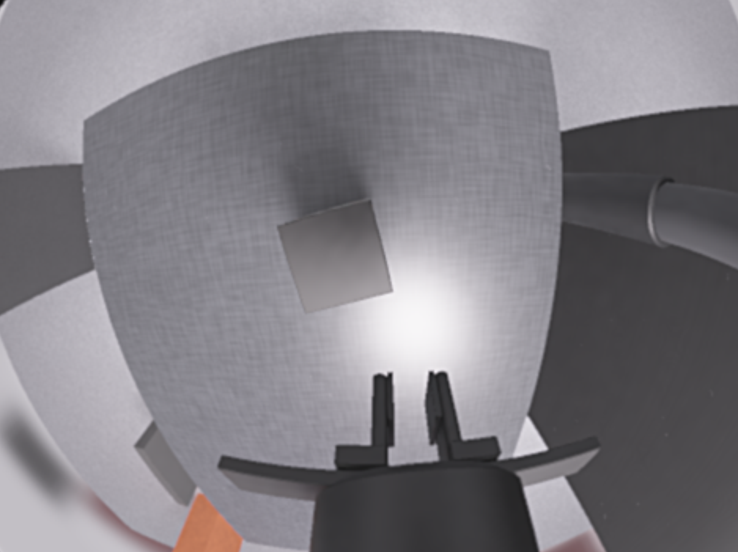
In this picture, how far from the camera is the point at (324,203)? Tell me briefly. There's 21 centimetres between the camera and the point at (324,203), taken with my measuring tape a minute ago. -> Using the given value, 21 centimetres.
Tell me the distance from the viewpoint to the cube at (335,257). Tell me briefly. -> The camera is 16.5 centimetres from the cube at (335,257).
